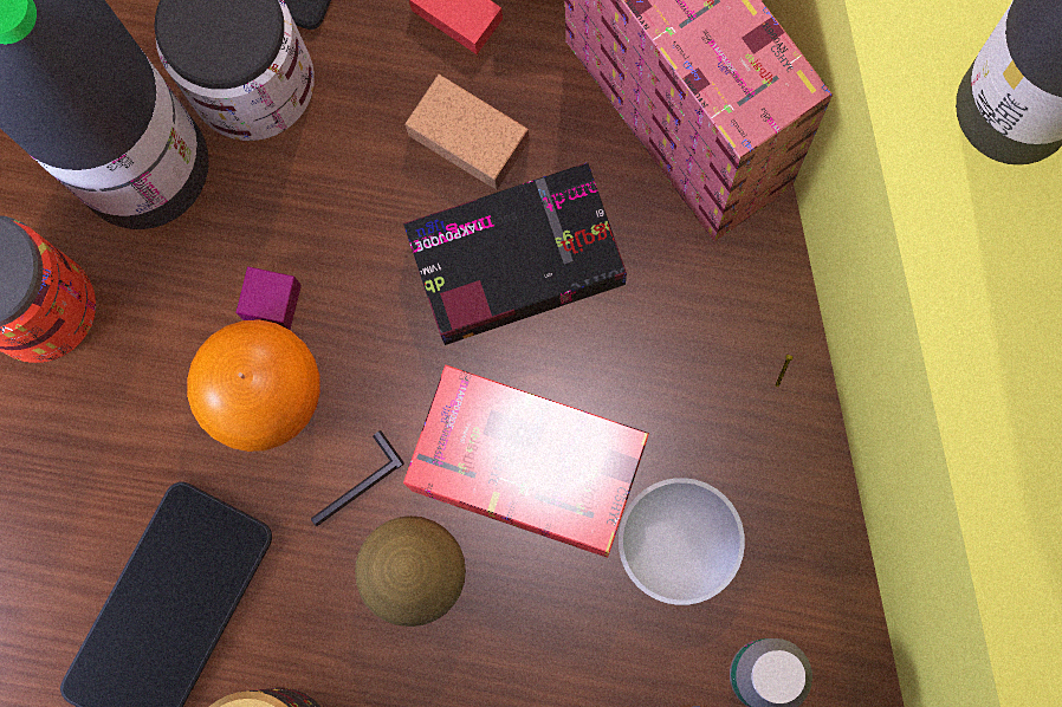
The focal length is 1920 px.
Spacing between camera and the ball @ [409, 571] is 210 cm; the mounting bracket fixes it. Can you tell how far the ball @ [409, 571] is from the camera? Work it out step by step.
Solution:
Distance = 210.0 cm (your figure)
Answer: 210.0 cm
